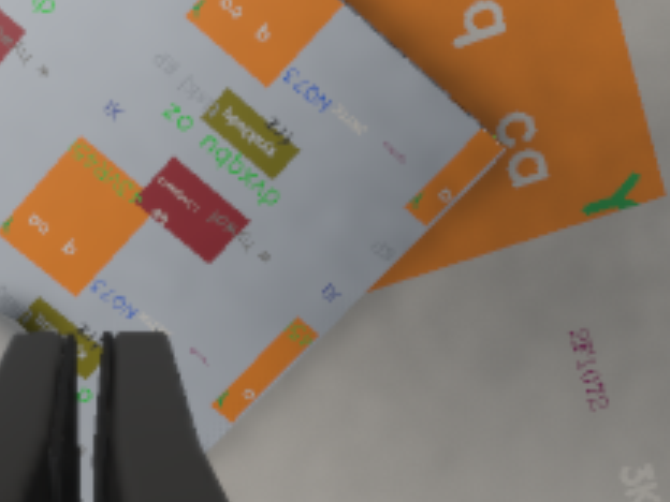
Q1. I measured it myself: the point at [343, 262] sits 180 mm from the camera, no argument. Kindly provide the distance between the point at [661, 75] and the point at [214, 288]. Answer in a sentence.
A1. I get 78 mm.

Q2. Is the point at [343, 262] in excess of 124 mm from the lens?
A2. yes

